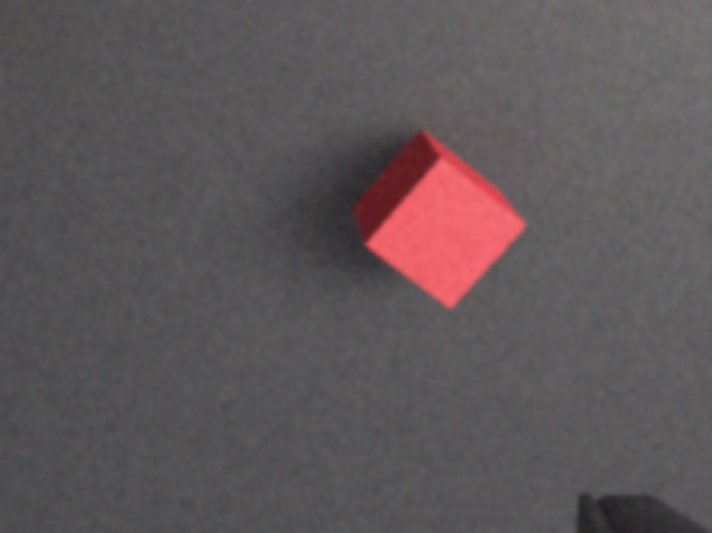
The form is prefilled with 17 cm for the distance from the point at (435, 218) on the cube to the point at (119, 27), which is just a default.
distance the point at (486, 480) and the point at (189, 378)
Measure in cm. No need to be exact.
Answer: 8 cm
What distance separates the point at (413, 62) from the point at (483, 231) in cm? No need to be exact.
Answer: 4 cm
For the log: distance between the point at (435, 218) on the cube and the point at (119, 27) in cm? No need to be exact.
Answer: 7 cm
